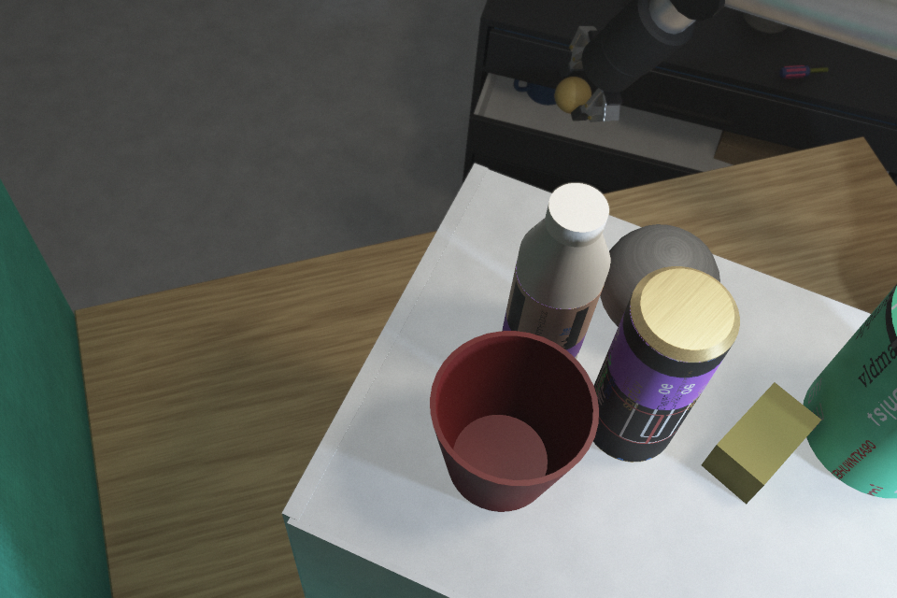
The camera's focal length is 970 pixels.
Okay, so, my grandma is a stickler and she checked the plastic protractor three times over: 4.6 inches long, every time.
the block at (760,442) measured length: 2.5 inches.
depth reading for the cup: 22.5 inches.
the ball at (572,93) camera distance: 44 inches.
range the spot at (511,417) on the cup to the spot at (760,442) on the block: 5.5 inches.
